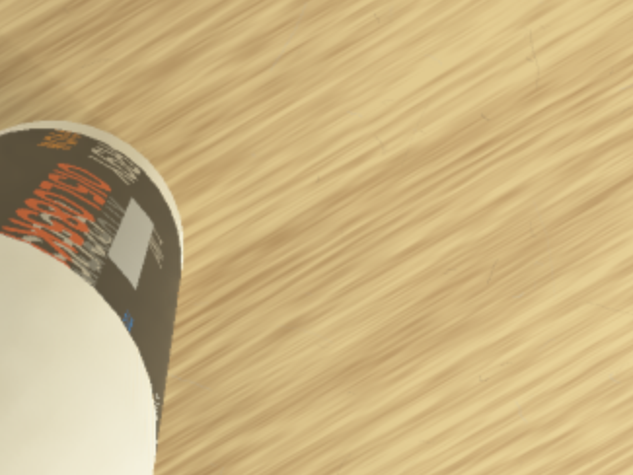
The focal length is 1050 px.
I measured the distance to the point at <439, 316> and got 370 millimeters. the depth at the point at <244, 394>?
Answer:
371 millimeters.
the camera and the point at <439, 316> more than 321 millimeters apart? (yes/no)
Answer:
Yes.
